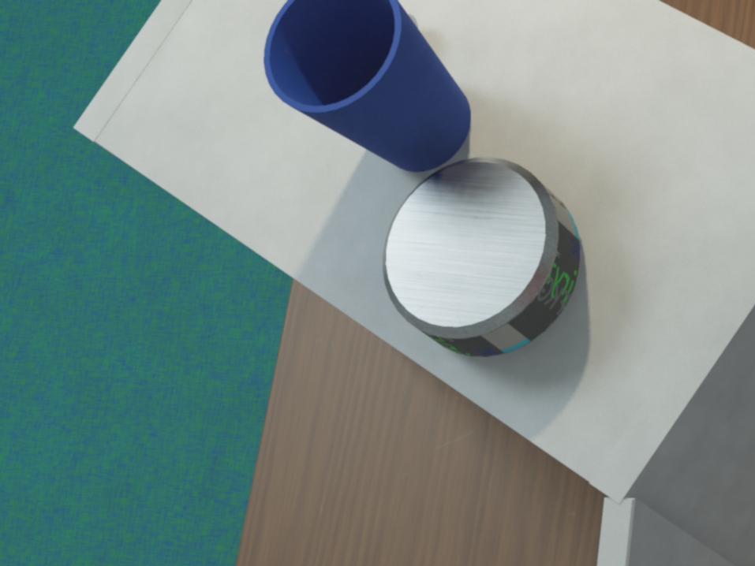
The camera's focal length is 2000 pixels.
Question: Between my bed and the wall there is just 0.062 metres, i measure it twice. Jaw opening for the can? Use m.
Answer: 0.087 metres

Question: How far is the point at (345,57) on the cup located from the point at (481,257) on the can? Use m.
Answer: 0.124 metres

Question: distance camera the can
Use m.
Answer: 0.868 metres

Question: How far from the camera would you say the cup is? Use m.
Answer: 0.919 metres

